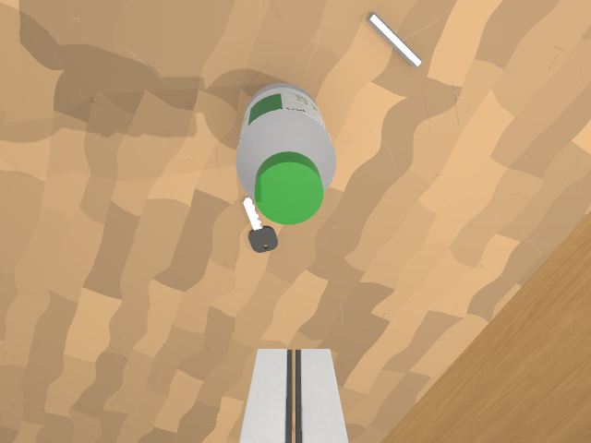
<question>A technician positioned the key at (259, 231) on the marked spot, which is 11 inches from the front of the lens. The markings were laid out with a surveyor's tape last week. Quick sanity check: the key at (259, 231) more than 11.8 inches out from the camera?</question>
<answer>no</answer>
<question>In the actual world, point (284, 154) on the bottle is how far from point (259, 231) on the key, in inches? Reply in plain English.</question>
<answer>4.9 inches</answer>
